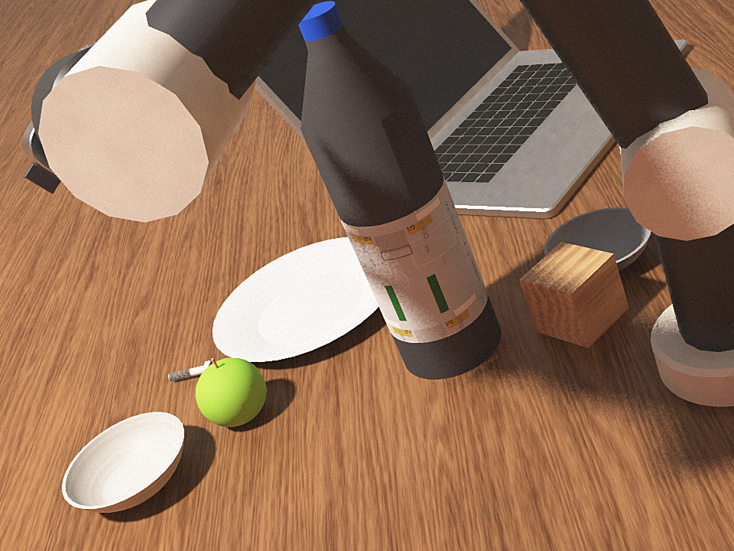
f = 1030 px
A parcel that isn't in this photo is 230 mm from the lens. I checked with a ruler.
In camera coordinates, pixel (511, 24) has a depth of 1464 mm.
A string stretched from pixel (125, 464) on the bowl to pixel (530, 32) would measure 830 mm.
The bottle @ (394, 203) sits 765 mm from the camera.
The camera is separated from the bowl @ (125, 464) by 912 mm.
